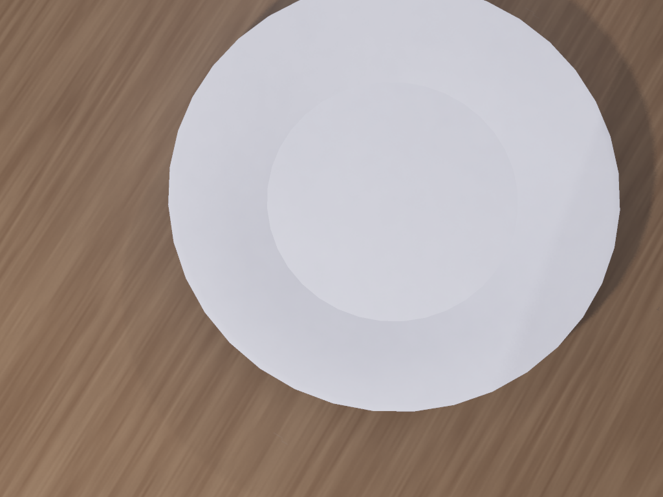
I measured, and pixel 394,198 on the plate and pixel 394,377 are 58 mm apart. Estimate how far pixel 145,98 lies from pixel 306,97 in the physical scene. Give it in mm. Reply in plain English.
51 mm

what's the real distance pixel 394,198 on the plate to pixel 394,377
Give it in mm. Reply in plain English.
It's 58 mm.

